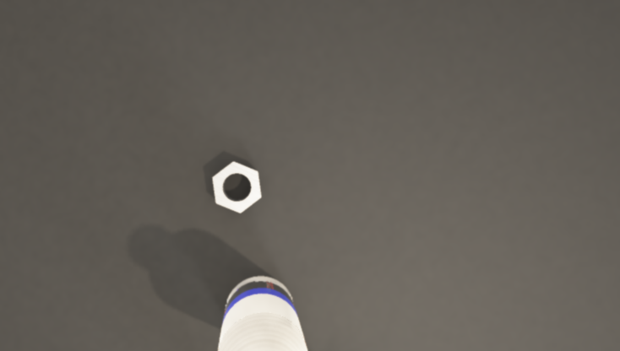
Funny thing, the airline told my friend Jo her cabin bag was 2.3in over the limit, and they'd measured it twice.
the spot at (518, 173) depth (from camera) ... 17.8in
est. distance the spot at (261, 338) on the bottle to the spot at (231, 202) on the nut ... 5.4in
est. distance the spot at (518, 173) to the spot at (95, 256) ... 15.7in
